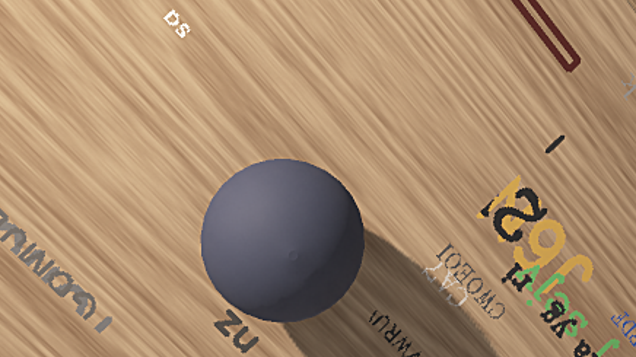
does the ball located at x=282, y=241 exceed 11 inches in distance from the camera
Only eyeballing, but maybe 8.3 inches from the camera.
no
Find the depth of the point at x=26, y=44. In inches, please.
approximately 11.1 inches
